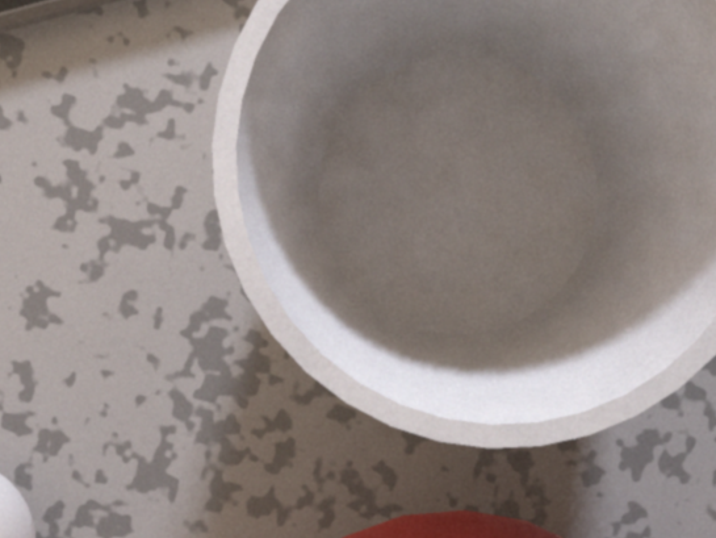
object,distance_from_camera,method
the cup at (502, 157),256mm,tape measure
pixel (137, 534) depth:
256mm
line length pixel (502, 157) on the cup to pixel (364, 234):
20mm
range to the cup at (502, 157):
256mm
